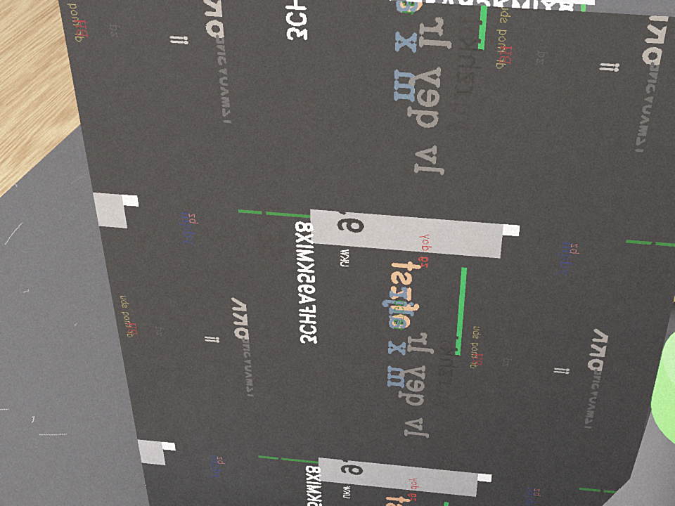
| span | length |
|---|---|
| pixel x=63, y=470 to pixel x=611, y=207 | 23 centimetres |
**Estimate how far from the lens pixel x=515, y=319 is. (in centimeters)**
approx. 33.3 centimetres

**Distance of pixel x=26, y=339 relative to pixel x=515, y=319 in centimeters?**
approx. 23.1 centimetres

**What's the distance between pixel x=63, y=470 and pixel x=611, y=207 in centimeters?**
23 centimetres

